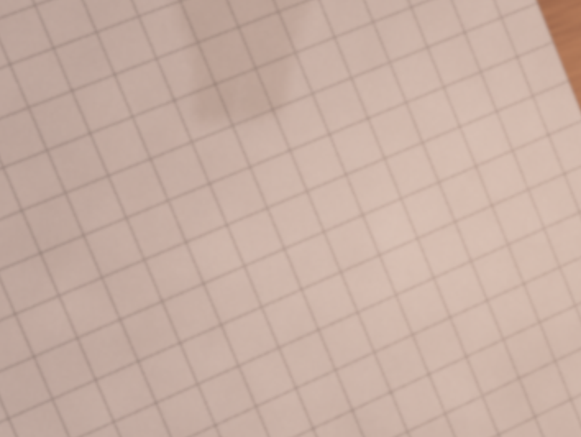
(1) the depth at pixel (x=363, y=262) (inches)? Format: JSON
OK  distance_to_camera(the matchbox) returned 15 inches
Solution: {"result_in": 8.1}
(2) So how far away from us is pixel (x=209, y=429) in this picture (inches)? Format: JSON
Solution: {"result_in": 7.6}
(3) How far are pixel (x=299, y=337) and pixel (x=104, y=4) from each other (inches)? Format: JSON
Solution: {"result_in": 3.9}
